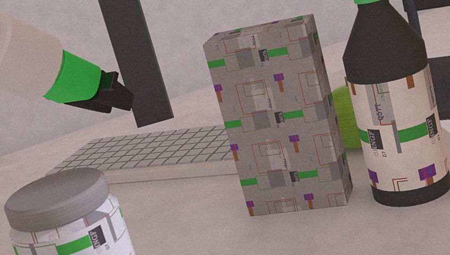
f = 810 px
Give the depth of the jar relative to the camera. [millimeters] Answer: approx. 494 mm
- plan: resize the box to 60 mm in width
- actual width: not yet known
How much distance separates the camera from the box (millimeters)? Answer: approx. 712 mm
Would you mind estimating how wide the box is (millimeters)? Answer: approx. 99 mm
